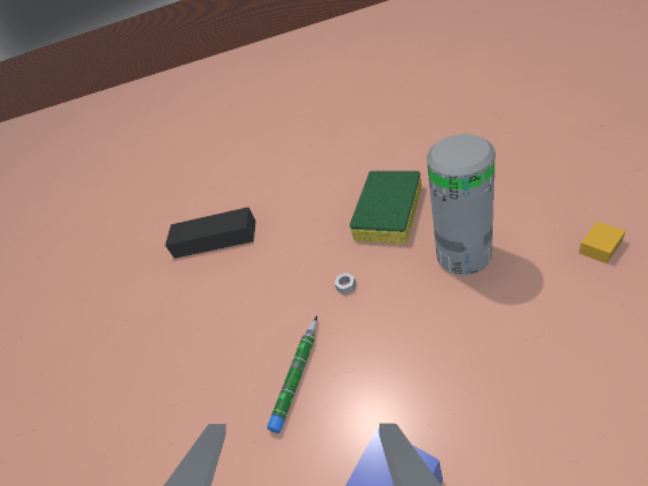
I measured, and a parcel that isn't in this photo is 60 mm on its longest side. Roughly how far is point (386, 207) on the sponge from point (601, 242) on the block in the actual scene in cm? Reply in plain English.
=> My estimate is 20.5 cm.
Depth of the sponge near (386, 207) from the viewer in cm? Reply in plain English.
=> It's 49.8 cm away.
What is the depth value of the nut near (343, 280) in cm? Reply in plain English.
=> Its depth is about 47.1 cm.
